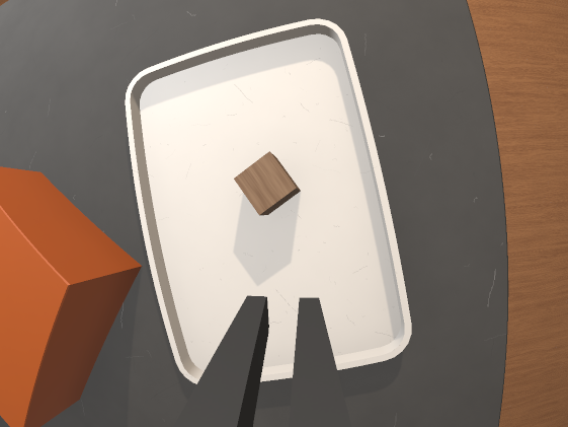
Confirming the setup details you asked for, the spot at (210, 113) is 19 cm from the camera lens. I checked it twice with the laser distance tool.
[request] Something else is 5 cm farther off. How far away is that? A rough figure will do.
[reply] 24 cm
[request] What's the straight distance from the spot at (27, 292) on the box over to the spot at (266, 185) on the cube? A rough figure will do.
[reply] roughly 13 cm
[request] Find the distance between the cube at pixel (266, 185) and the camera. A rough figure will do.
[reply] roughly 16 cm
